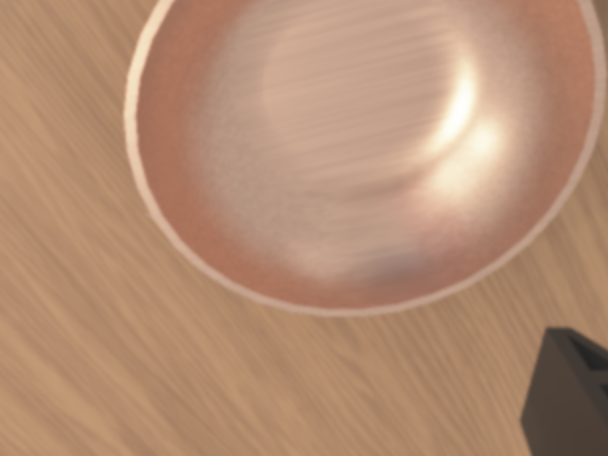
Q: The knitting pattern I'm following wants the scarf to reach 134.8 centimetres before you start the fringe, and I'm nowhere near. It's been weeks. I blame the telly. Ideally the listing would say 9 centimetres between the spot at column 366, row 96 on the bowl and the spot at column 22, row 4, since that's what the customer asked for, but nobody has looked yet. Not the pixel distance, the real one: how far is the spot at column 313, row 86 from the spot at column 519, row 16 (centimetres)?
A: 6.5 centimetres
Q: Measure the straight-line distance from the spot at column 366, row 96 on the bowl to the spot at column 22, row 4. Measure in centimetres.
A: 11.4 centimetres
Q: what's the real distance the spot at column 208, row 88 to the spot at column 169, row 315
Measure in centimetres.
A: 10.3 centimetres
